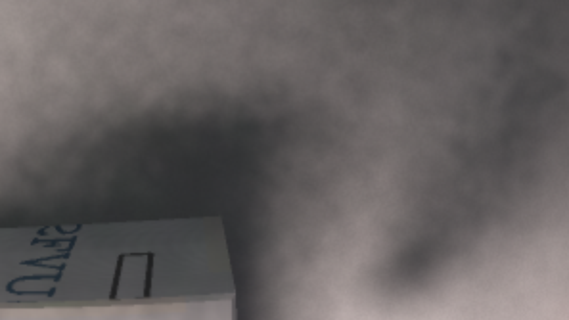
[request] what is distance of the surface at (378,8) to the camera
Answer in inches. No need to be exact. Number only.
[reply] 5
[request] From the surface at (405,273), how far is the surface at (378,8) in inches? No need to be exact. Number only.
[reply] 3
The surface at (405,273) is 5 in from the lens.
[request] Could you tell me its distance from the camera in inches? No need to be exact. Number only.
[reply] 5
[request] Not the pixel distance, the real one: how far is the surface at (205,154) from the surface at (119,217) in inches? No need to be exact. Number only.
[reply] 1
